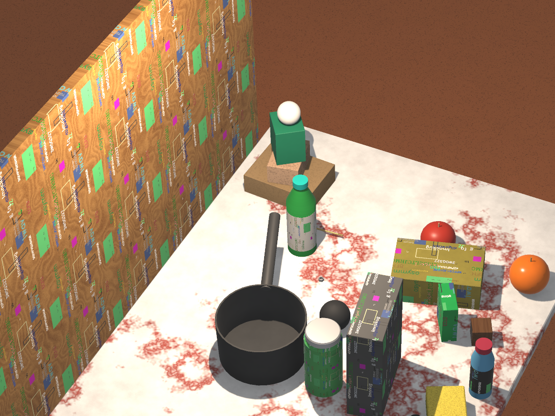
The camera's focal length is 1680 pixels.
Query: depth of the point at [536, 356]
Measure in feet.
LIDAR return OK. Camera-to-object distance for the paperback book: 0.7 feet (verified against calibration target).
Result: around 13.7 feet
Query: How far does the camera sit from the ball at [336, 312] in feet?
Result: around 10.3 feet
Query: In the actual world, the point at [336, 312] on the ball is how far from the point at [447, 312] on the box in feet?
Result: around 0.7 feet
